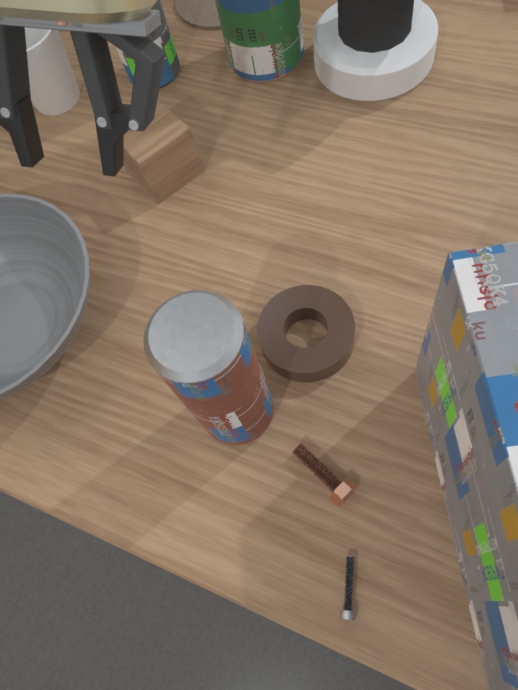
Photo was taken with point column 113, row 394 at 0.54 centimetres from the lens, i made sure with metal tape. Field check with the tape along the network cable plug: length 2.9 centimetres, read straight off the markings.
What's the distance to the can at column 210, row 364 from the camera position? 27.6 centimetres
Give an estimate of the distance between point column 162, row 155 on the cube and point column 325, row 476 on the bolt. 28.6 centimetres
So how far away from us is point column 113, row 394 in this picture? It looks closer to 42.6 centimetres, so I'd double-check that 0.54 centimetres.
